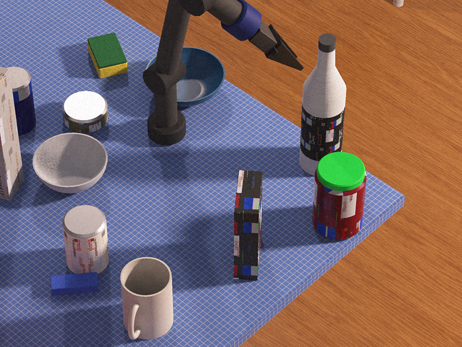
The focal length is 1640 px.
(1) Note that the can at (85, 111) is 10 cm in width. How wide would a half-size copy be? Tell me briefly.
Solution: That would be 5 cm.
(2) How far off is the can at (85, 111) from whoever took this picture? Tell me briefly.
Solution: Depth: 364 cm.
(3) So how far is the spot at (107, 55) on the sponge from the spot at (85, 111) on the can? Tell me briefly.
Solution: 19 cm
